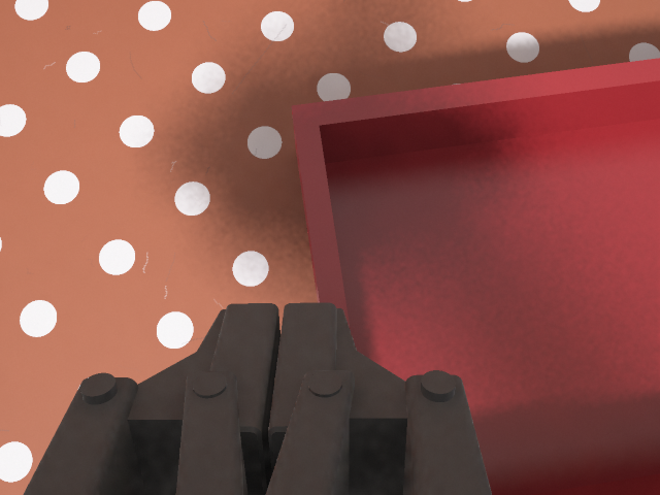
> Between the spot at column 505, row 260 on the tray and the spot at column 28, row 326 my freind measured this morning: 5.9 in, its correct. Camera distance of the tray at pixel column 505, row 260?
7.6 in
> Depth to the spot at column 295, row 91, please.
8.1 in
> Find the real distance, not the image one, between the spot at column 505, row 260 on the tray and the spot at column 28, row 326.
5.9 in
